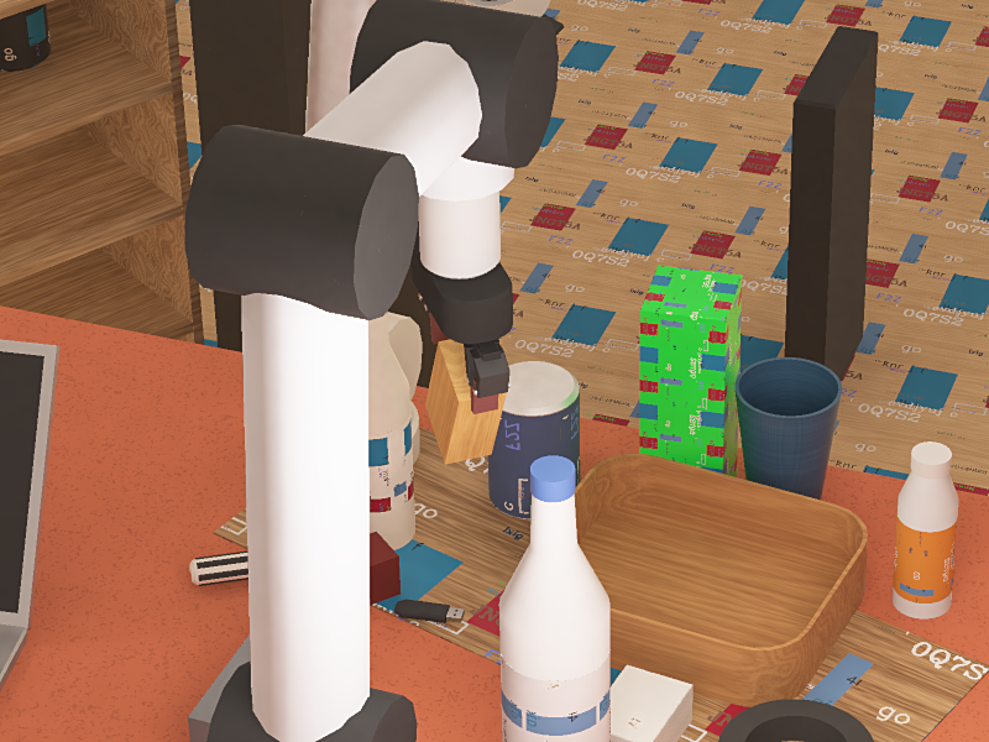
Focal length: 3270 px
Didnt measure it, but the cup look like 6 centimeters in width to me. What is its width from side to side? 8 centimeters
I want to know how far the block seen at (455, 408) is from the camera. 226 centimeters
